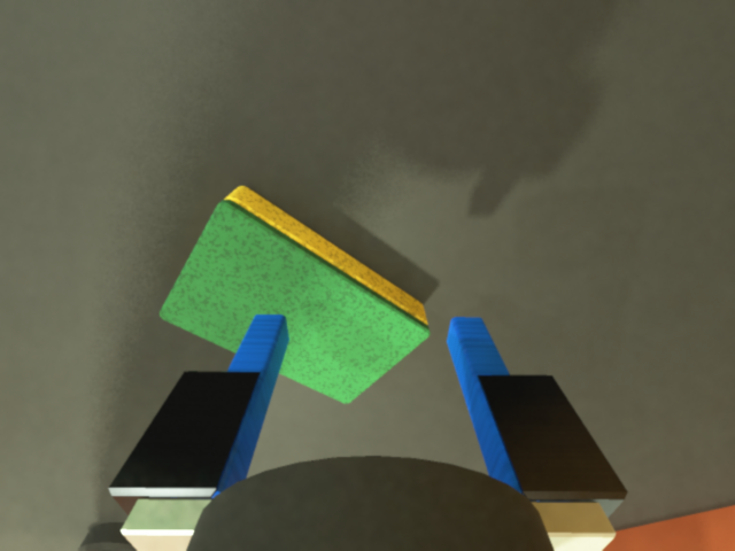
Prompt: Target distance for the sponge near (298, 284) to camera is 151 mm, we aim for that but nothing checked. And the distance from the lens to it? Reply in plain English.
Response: Somewhere near 137 mm.

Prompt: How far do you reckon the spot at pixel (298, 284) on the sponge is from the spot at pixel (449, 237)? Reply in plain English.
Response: Just about 76 mm.

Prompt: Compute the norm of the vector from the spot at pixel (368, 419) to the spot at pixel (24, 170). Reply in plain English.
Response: That's roughly 235 mm.

